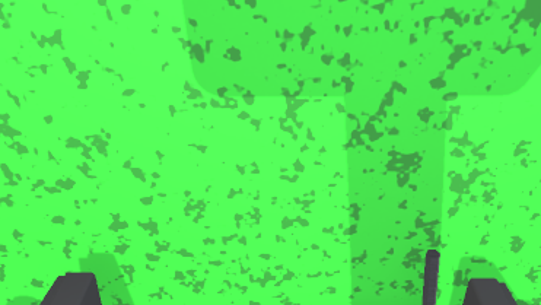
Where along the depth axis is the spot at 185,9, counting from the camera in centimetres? The z-distance from the camera to the spot at 185,9 is 8.3 centimeters.
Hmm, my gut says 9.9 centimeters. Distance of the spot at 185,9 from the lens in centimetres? The distance between the lens and the spot at 185,9 is 8.3 centimeters.
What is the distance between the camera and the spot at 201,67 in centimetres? Measured from the camera, the spot at 201,67 is 8.8 centimeters away.
